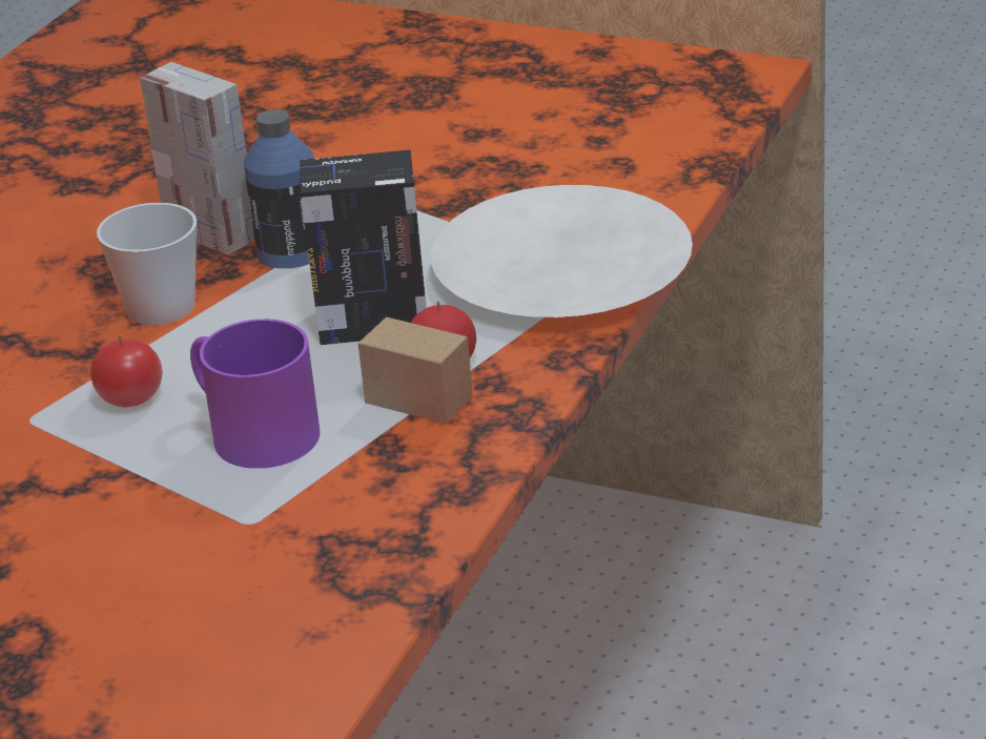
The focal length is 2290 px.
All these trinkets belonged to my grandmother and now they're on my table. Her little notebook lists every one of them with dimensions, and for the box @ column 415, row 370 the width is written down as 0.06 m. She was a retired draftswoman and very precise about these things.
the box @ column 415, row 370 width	0.06 m
